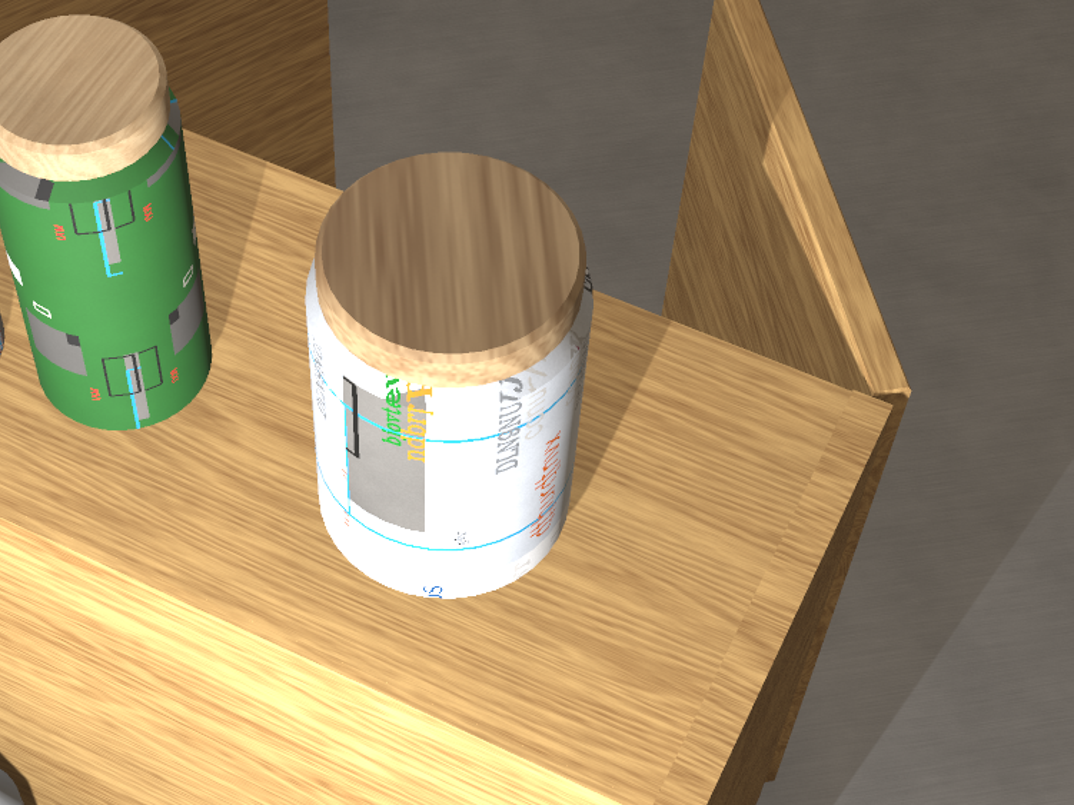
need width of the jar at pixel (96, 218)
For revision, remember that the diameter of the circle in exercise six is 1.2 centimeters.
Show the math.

Depth: about 62.9 cm
Edge pixels: (4, 245), (190, 199)
Span in pixels = sqrt((190 - 4)^2 + (245 - 199)^2) = 192 px
Focal length: about 2070 px
Real span = depth * span in pixels / focal length = 62.9 * 192 / 2070 = 5.8 cm
